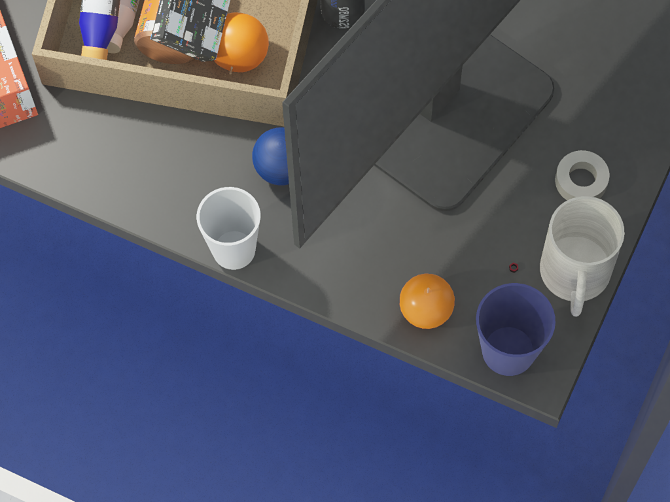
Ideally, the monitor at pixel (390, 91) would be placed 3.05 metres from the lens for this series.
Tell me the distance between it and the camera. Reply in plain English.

Maybe 1.92 metres.

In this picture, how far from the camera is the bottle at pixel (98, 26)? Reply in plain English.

I'd estimate 2.14 metres.

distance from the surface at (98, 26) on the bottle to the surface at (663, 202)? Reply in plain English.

approx 1.11 metres

